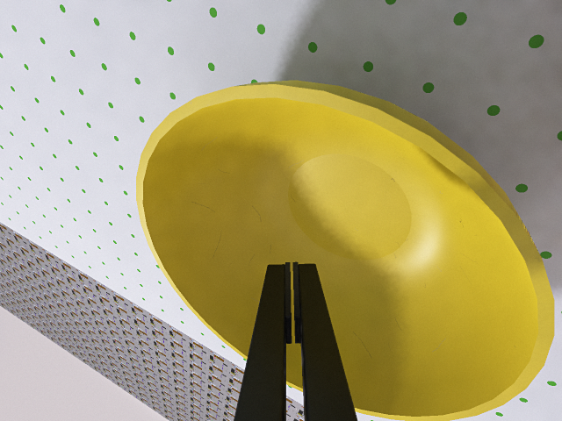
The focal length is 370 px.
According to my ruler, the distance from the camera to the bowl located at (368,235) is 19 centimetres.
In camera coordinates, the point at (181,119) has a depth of 12.3 centimetres.
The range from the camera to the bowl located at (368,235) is 19 centimetres.
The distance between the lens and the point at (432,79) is 13.9 centimetres.
